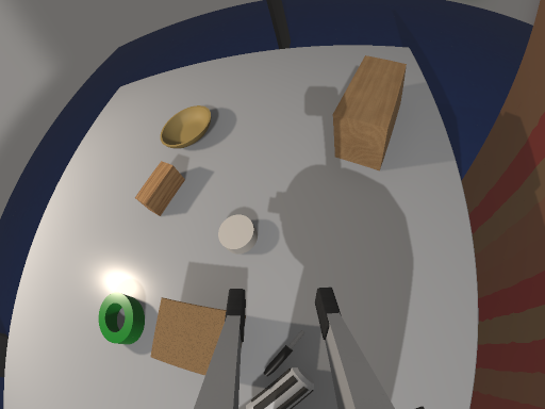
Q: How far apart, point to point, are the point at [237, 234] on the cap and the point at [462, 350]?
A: 230 millimetres
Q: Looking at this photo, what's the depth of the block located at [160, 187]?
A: 269 millimetres
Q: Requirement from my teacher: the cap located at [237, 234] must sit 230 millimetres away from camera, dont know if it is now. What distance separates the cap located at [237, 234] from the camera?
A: 232 millimetres
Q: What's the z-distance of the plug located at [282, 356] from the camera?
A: 177 millimetres
